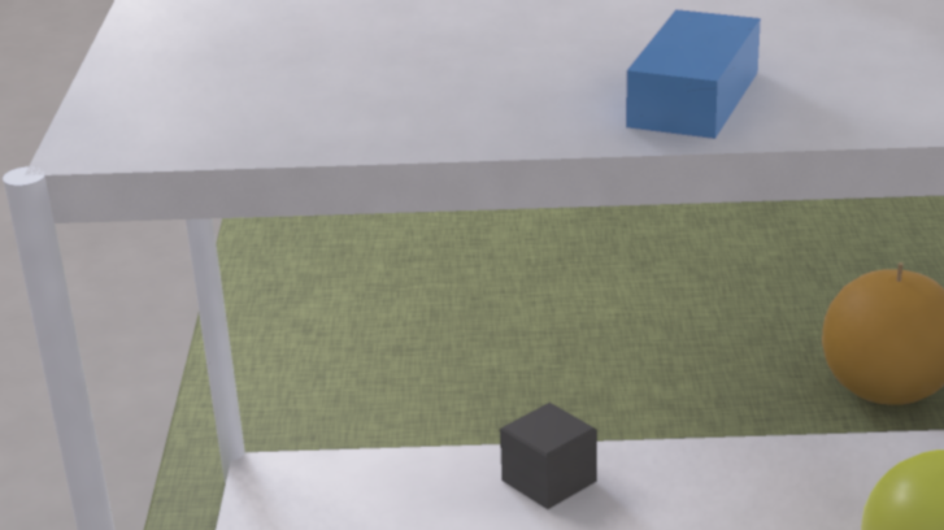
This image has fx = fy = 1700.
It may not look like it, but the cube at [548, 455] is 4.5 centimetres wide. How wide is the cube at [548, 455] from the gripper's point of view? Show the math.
Physical size = 4.5 cm (your figure)
Answer: 4.5 cm
